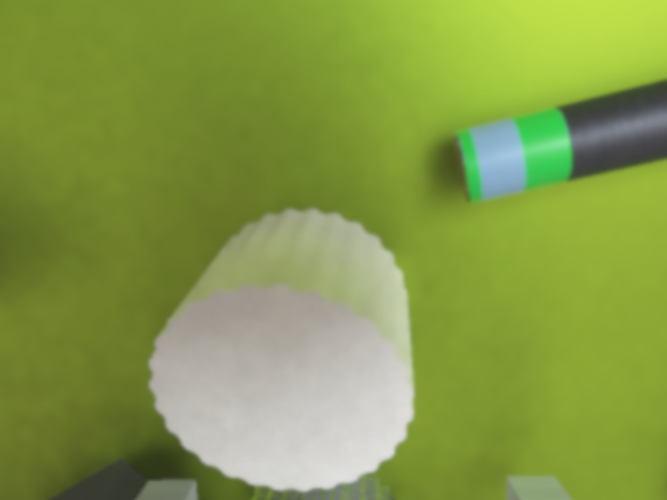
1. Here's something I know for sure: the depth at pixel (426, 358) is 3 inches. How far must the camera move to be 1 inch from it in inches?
2 inches
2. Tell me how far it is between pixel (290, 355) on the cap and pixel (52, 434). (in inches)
3 inches
